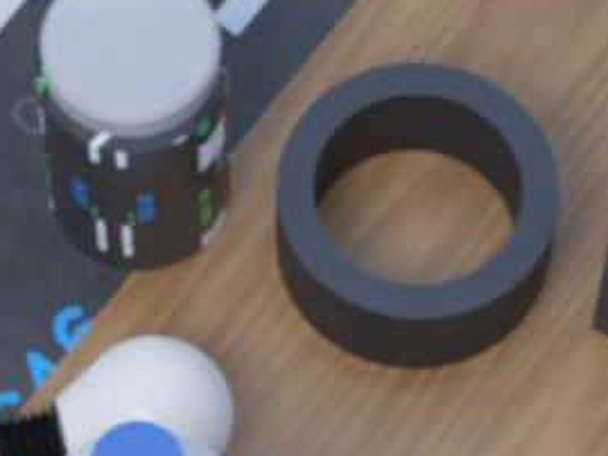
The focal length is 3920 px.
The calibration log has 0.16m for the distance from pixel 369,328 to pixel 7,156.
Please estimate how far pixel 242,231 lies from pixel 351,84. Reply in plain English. It comes to 0.07m.
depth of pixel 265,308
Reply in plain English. 1.43m from the camera.
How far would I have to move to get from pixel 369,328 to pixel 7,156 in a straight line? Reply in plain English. Using the given value, 0.16m.
